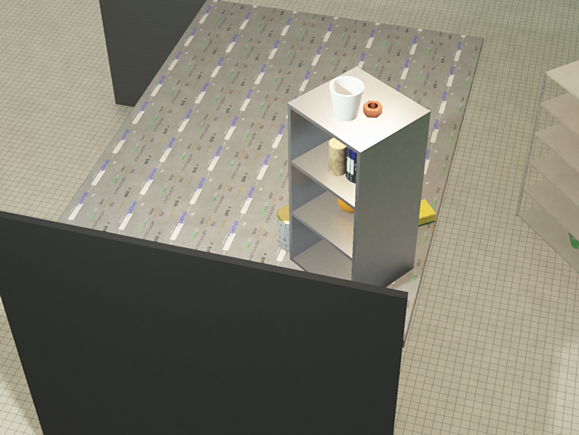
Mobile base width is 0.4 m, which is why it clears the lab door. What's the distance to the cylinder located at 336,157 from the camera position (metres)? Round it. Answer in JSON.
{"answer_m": 2.3}
